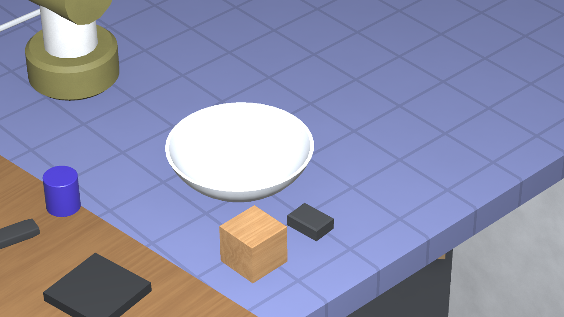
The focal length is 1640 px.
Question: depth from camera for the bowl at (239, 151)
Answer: 133.4 cm.

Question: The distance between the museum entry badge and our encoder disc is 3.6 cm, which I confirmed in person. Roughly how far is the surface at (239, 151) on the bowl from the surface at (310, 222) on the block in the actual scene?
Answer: 11.6 cm.

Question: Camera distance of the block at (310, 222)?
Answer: 124.9 cm.

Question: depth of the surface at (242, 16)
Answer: 150.4 cm.

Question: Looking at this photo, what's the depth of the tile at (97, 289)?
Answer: 119.5 cm.

